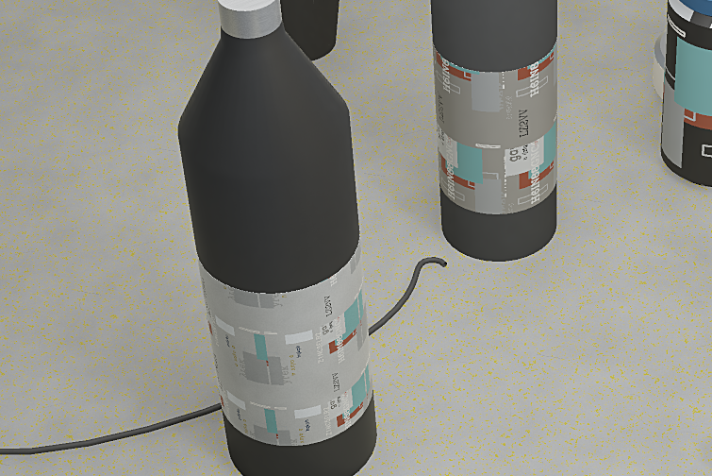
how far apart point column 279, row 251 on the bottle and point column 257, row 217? 0.025 metres
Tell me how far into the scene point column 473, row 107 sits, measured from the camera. 1.165 metres
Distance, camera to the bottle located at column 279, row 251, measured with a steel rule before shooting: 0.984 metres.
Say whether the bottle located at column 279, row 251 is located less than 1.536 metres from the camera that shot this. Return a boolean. true
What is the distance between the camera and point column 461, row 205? 1.223 metres
